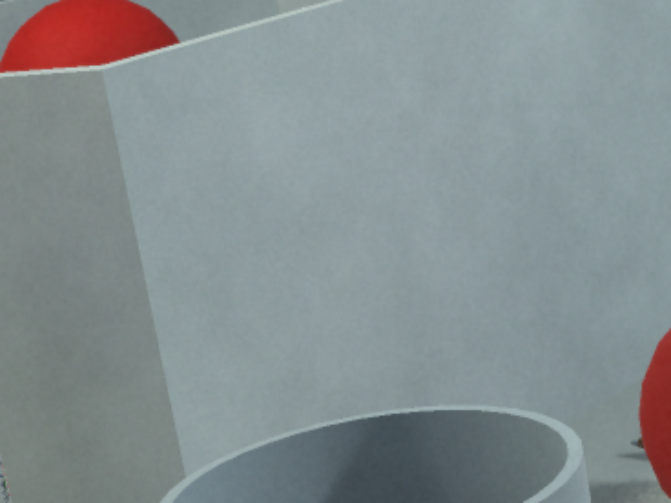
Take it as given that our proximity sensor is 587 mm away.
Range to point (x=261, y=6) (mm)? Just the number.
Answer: 1010
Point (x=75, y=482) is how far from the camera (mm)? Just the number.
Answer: 595
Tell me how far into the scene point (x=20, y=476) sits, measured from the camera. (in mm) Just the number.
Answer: 612
